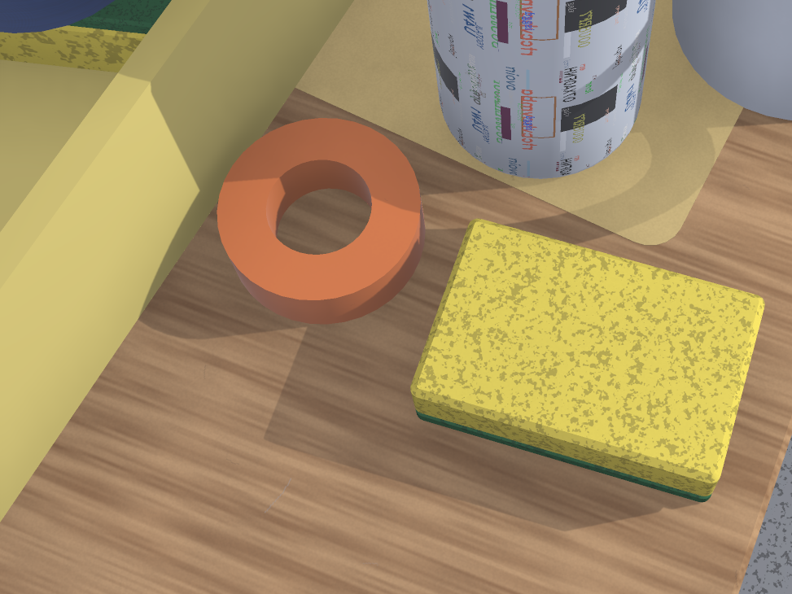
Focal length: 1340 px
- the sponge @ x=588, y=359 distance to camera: 37.9 centimeters
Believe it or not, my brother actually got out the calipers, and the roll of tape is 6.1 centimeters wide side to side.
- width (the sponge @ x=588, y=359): 6.2 centimeters
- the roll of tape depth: 41.6 centimeters
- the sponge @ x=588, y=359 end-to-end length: 9 centimeters
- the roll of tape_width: 6.1 centimeters
